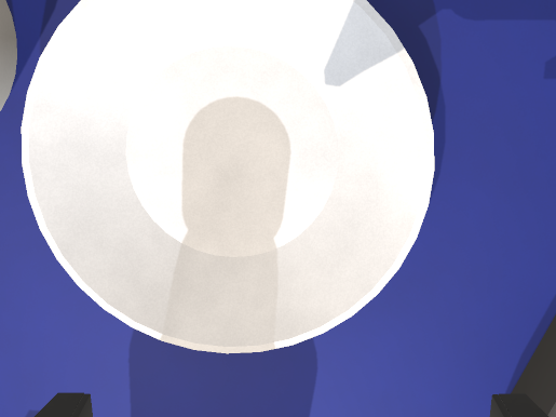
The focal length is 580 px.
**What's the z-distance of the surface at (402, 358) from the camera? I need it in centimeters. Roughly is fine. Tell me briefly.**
Around 26 cm.

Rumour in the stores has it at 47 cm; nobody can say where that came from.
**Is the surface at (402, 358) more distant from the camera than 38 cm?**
no

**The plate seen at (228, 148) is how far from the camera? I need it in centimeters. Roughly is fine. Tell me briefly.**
Roughly 24 cm from the viewpoint.

